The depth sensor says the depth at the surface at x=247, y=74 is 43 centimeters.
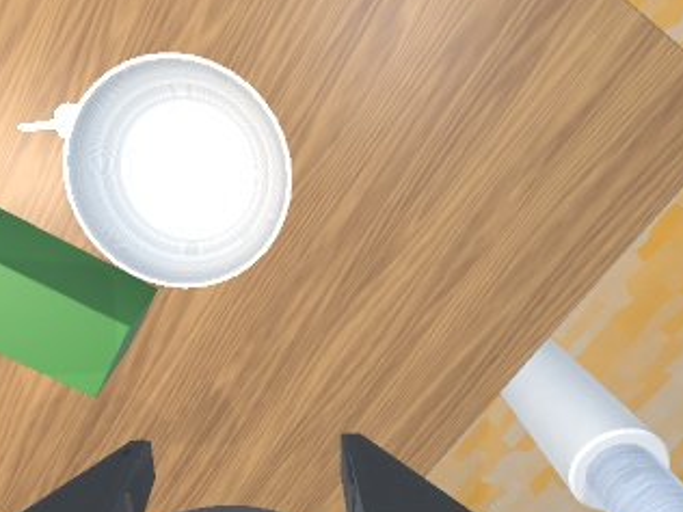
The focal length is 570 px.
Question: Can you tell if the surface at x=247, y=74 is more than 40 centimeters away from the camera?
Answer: Yes

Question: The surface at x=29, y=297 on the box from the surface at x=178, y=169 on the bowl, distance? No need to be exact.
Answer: It comes to 14 centimeters.

